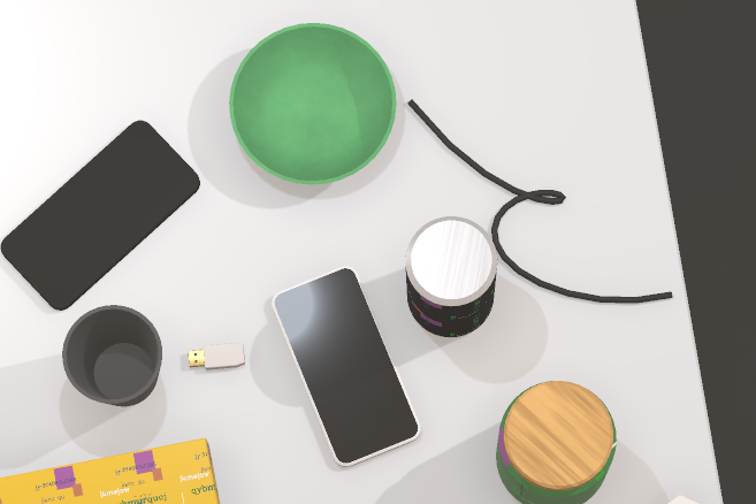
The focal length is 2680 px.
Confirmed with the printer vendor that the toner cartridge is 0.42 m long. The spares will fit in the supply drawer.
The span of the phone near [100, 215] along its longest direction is 0.15 m.
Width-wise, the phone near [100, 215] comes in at 0.07 m.
